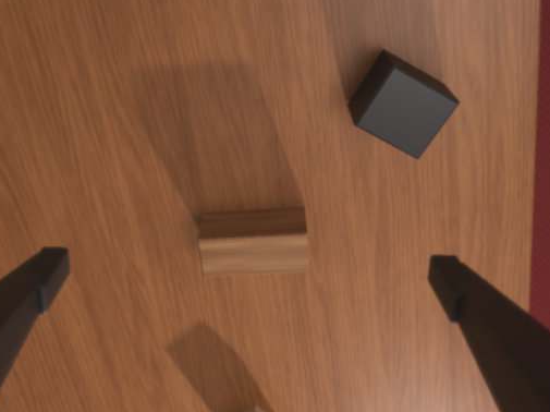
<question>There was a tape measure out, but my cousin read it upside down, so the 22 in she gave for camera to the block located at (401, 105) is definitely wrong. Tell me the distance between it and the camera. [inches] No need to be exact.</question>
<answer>Close to 14 in.</answer>
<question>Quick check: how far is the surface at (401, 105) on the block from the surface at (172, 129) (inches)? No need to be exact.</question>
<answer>~6 in</answer>
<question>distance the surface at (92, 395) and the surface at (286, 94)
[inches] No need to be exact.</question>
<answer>12 in or so.</answer>
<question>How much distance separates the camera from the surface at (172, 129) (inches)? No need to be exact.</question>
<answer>About 16 in from the camera.</answer>
